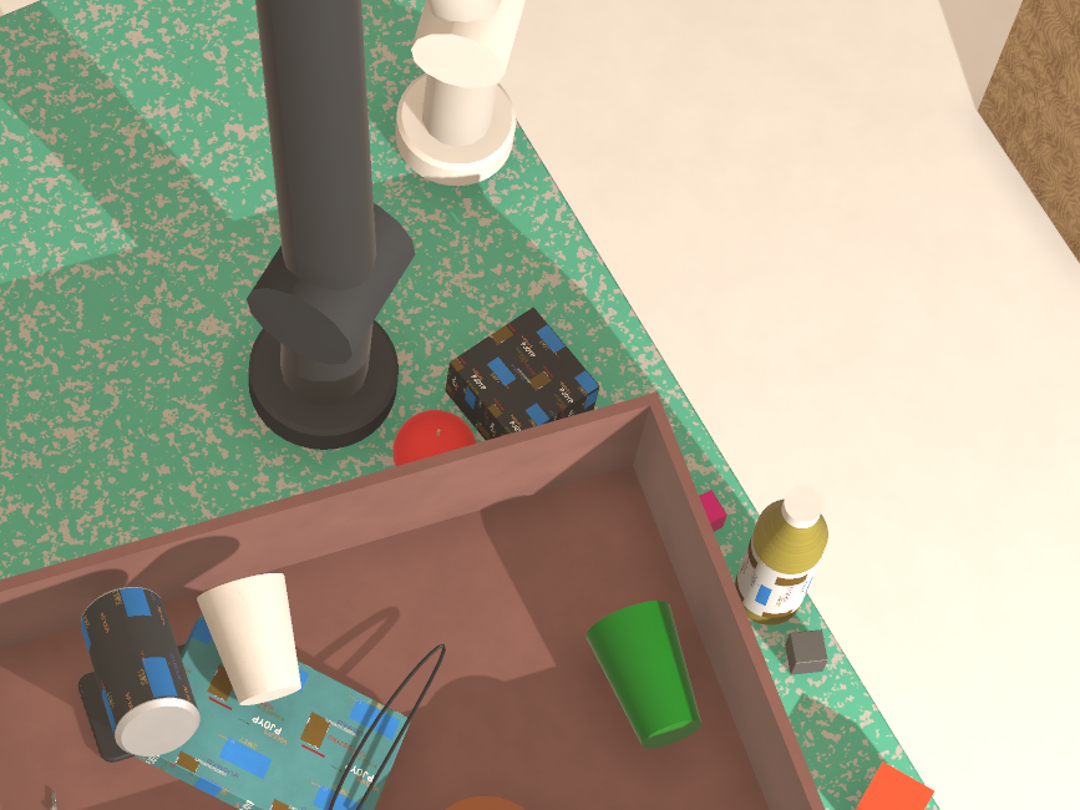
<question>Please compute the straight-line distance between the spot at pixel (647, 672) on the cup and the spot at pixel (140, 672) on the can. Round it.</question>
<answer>Just about 0.4 metres.</answer>
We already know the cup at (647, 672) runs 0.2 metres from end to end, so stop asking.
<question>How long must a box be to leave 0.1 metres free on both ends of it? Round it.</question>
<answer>Going by the figure you gave, it's 0.4 metres.</answer>
